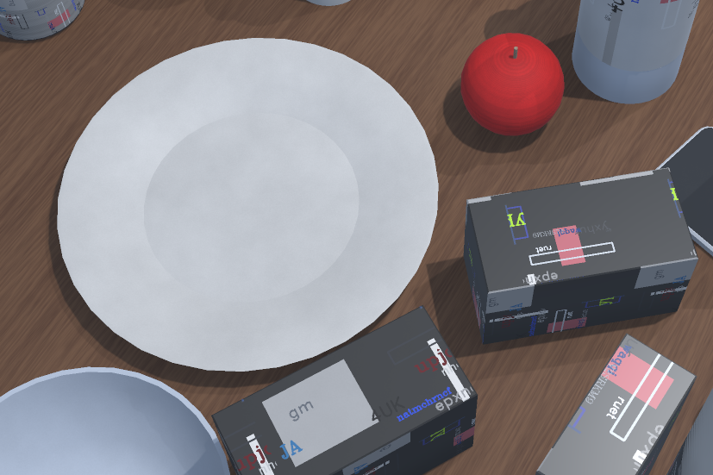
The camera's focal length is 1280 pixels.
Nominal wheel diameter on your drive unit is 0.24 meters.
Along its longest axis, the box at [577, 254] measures 0.14 meters.
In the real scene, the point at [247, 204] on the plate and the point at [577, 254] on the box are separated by 0.23 meters, point to point.
